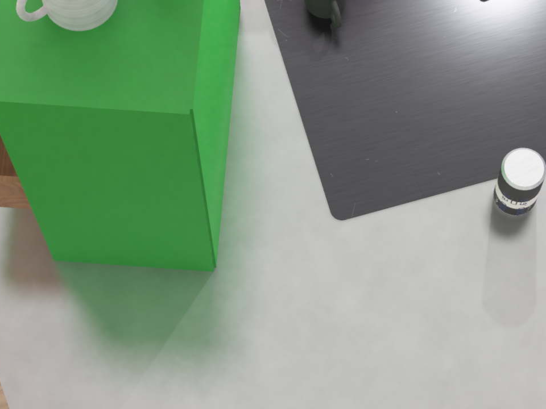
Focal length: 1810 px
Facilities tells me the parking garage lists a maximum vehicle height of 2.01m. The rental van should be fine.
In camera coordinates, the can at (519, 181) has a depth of 2.63m.
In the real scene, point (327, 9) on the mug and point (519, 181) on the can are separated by 0.43m, point to point.
